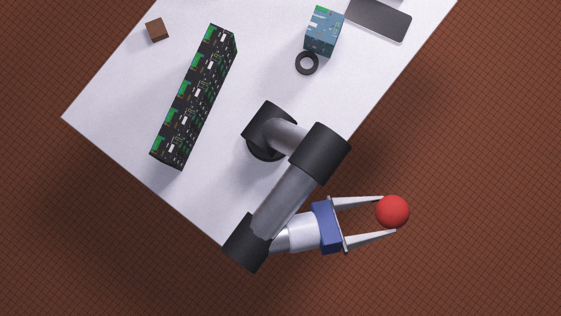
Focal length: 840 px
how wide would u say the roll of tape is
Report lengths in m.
0.05 m

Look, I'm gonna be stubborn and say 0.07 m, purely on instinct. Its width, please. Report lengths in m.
0.05 m

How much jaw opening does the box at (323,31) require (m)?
0.07 m

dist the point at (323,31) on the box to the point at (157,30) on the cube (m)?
0.39 m

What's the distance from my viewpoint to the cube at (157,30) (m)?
1.92 m

